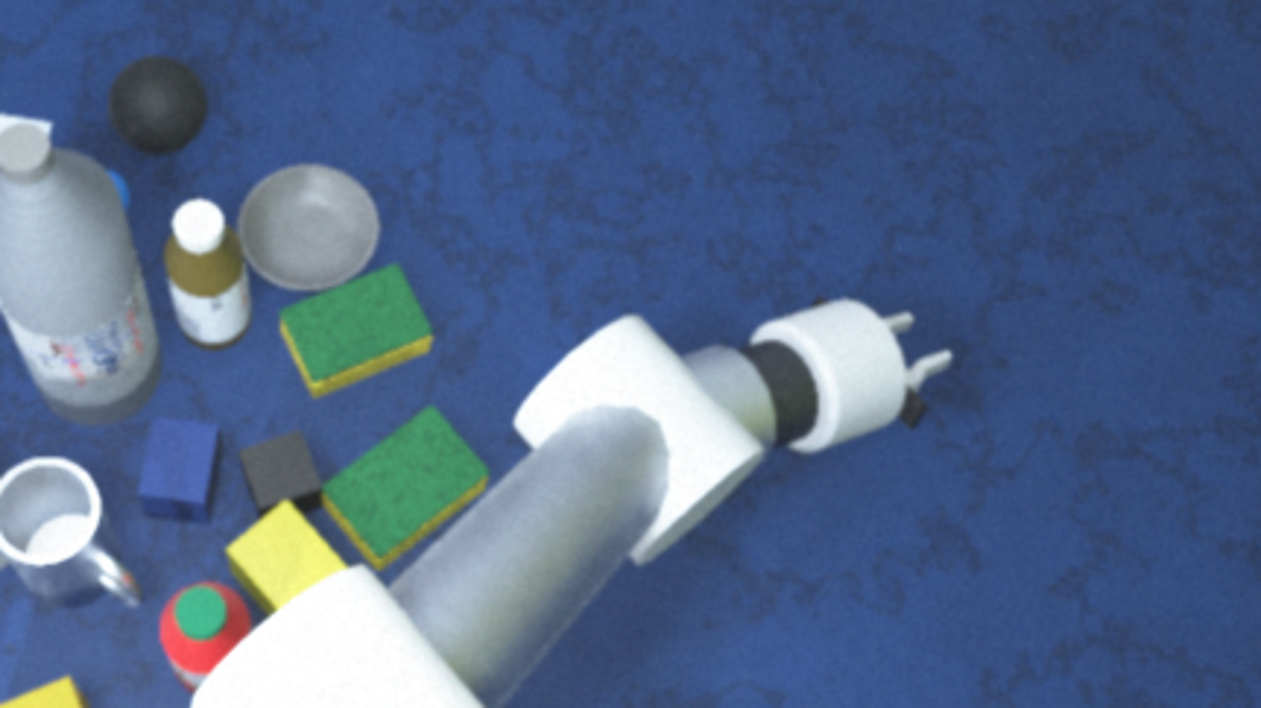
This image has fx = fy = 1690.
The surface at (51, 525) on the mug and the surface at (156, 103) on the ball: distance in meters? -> Approx. 0.302 m
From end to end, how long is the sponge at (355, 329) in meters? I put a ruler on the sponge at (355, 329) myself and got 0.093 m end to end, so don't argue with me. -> 0.093 m
